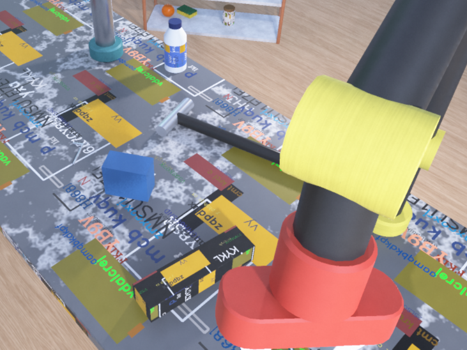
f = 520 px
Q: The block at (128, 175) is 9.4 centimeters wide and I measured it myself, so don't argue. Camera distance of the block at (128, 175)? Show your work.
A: Real size = 9.4 cm, as given
Opposite edges: (102, 171), (154, 180)
Size in pixels = √((154 - 102)² + (180 - 171)²) = 53 px
Distance = focal length × real size / size in pixels = 520 × 9.4 / 53 = 92.2 cm
